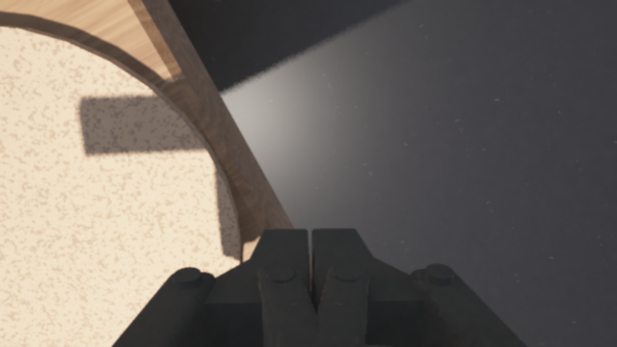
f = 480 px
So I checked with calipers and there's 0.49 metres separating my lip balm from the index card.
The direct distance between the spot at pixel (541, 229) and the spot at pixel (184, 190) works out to 1.196 metres.
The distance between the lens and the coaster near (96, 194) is 0.1 metres.
